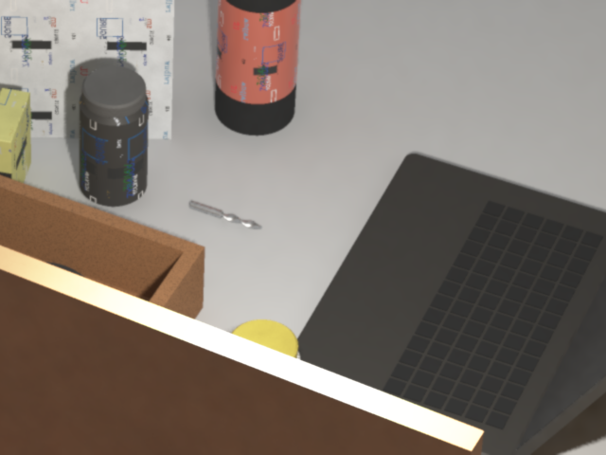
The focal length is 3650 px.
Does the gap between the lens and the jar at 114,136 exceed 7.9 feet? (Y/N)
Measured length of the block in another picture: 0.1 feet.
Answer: Y
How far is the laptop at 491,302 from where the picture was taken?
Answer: Its depth is about 10.7 feet.
